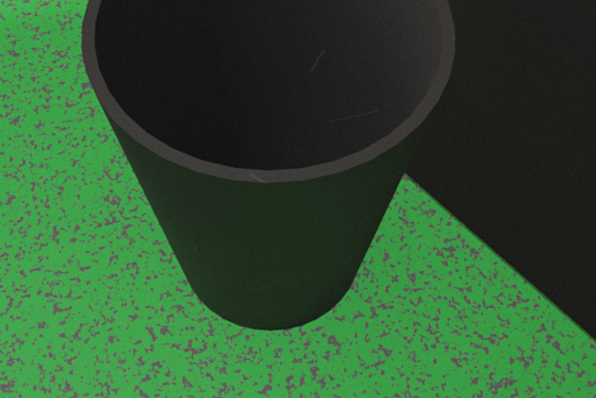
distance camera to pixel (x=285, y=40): 26 centimeters
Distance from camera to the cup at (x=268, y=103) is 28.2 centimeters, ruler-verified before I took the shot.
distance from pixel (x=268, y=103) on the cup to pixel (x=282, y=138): 1.7 centimeters
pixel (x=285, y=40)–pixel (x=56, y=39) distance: 12.5 centimeters
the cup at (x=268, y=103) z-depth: 28.2 centimeters
